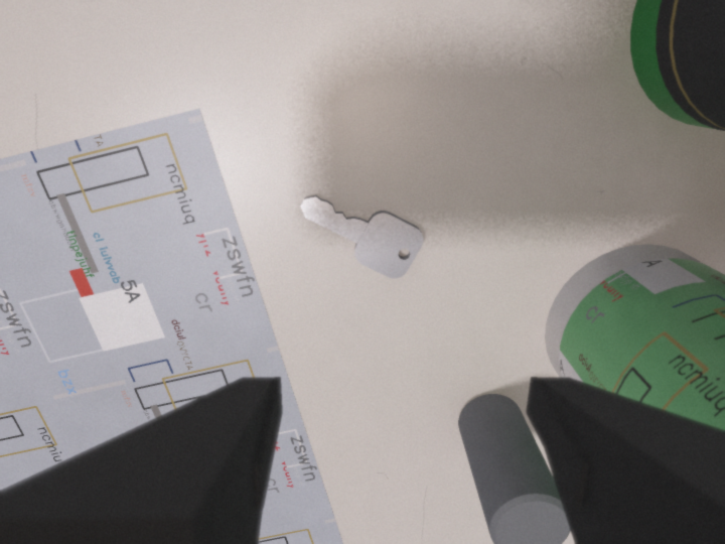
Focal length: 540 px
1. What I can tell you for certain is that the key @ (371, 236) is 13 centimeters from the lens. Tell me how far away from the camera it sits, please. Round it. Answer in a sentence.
The distance from the camera to the key @ (371, 236) is 13 centimeters.
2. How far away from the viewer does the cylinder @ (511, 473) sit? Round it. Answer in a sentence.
The distance from the camera to the cylinder @ (511, 473) is 12 centimeters.
